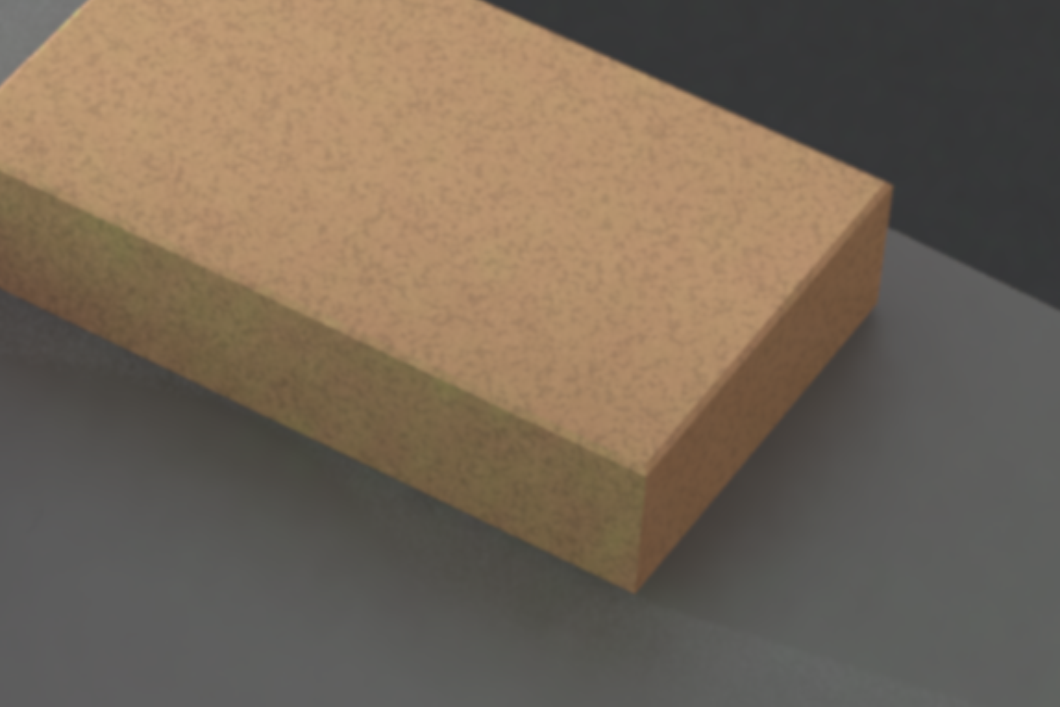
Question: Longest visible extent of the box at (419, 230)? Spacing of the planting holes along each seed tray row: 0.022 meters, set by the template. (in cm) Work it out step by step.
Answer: Distance ≈ 82.9 cm
Opposite edges: (44, 43), (791, 403)
Apparent size = √((791 - 44)² + (403 - 43)²) = 829 px
Focal length ≈ 6410 px
Physical size = distance · apparent size / focal length = 82.9 · 829 / 6410 = 10.7 cm
